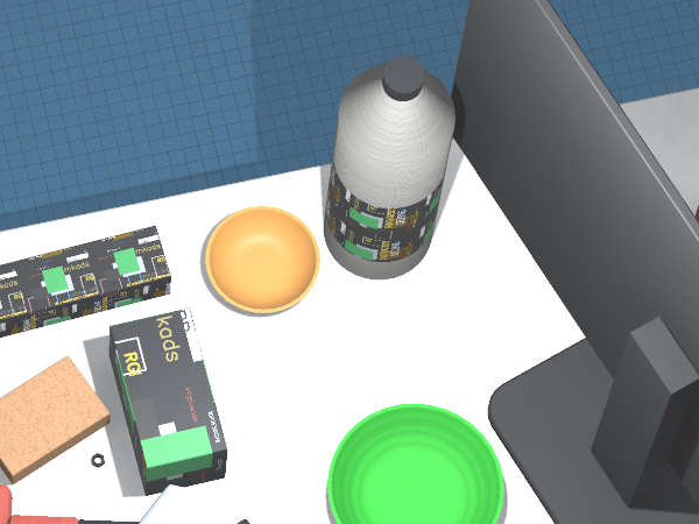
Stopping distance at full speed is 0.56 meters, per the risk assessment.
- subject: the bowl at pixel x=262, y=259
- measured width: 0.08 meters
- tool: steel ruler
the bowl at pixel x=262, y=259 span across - 0.08 meters
